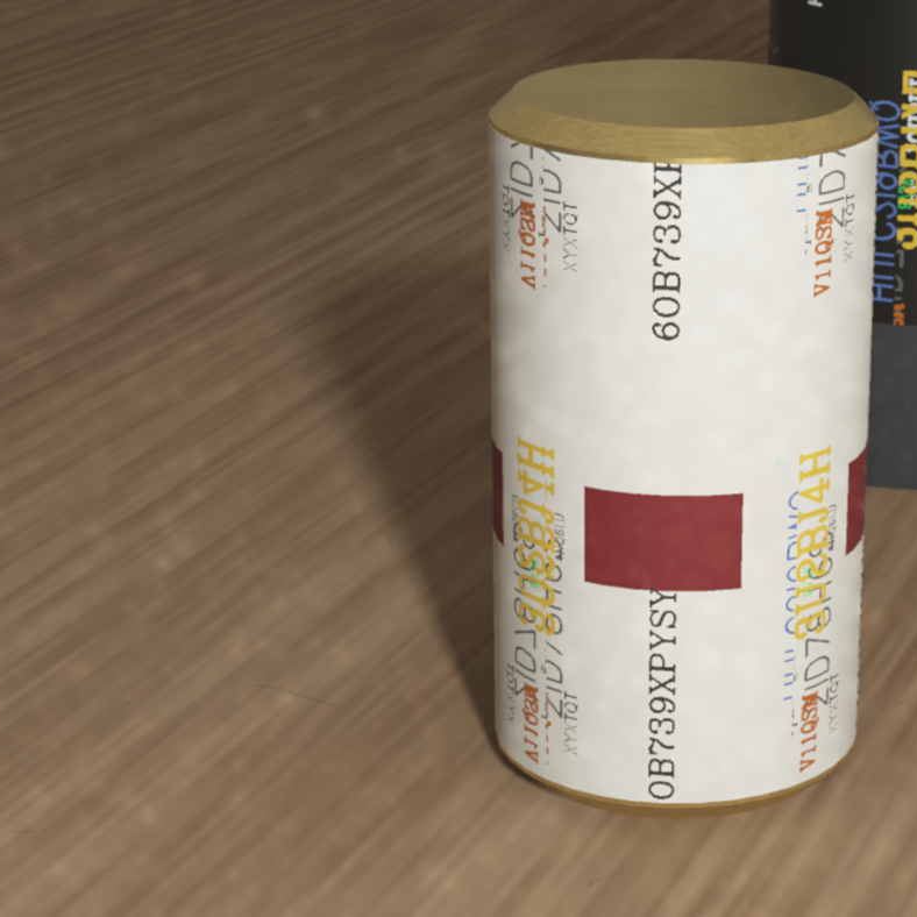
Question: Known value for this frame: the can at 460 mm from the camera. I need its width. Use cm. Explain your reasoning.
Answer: Distance ≈ 46.0 cm (as stated)
Edge pixels: (492, 438), (866, 438)
Span in pixels = 866 - 492 = 374 px
Focal length ≈ 2690 px
Real span = distance × span in pixels / focal length = 46.0 × 374 / 2690 = 6.4 cm
